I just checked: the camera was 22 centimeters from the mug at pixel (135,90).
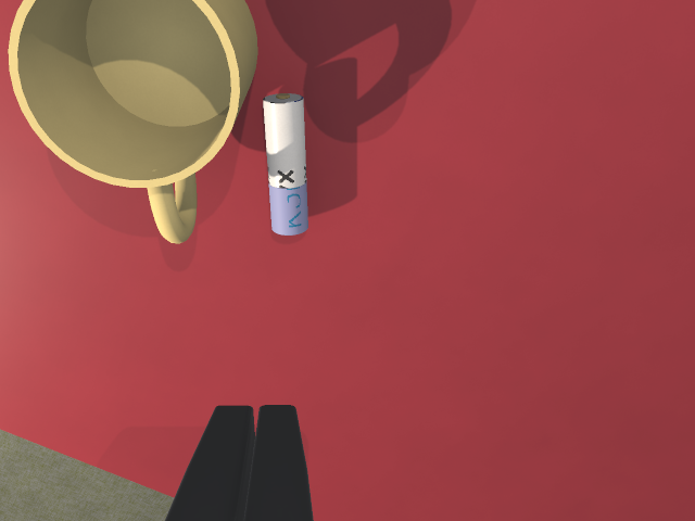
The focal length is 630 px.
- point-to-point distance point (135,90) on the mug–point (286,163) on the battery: 6 centimeters.
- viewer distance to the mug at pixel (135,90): 22 centimeters.
